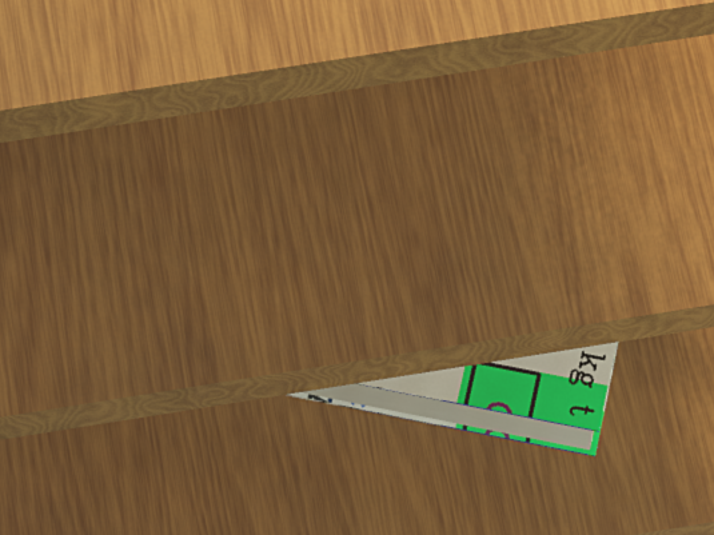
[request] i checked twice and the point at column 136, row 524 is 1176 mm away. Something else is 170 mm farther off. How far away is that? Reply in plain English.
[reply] It works out to 1346 mm.
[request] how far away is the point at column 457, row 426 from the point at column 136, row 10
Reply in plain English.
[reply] From the point at column 136, row 10 to the point at column 457, row 426 it is 377 mm.
